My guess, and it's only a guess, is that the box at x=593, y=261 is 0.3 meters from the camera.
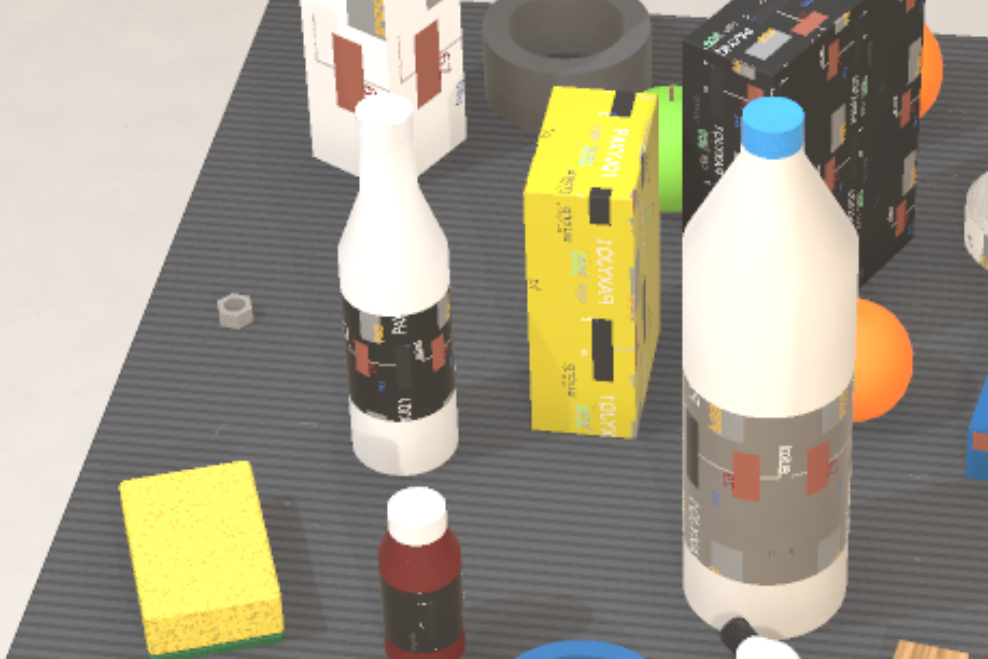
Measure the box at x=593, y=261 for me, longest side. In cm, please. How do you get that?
Depth ≈ 190.0 cm
Opposite edges: (590, 88), (594, 433)
Size in the image = √((594 − 590)² + (433 − 88)²) = 345 px
Focal length ≈ 3380 px
True size = depth × size in the image / focal length = 190.0 × 345 / 3380 = 19.4 cm
